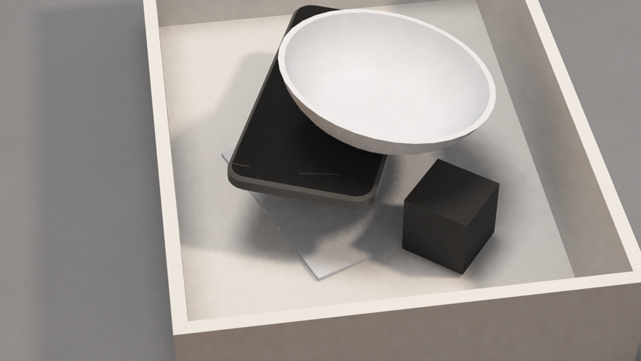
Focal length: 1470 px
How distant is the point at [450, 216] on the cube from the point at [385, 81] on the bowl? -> 92 mm
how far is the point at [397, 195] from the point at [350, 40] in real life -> 82 mm
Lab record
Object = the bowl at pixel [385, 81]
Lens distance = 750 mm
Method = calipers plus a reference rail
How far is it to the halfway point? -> 375 mm
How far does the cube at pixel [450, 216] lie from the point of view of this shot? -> 694 mm
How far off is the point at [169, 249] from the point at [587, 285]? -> 178 mm
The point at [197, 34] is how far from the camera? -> 852 mm
